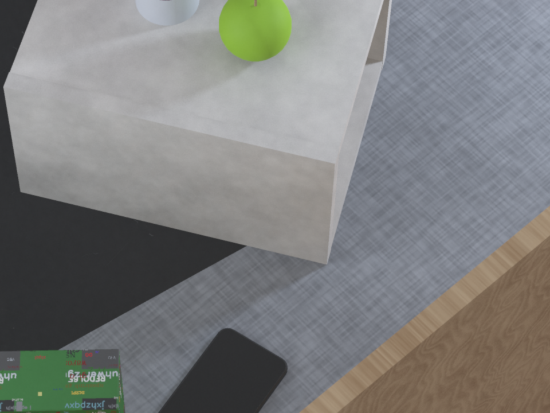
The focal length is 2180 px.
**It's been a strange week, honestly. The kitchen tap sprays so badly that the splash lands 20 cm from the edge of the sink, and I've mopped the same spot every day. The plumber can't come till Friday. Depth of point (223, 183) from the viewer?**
204 cm

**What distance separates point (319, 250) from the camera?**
210 cm

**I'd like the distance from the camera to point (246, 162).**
199 cm

